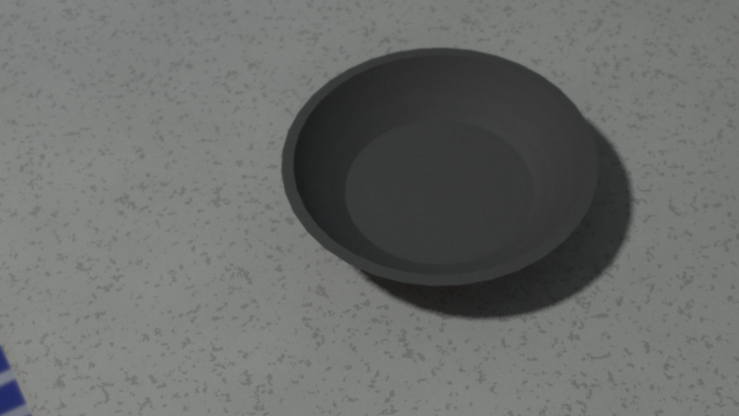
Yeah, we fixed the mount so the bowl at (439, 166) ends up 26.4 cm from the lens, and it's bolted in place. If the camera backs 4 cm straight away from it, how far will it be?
30.4 cm
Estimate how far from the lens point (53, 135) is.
27.9 cm
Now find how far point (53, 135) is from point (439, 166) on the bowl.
9 cm
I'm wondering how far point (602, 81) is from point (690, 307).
6.6 cm
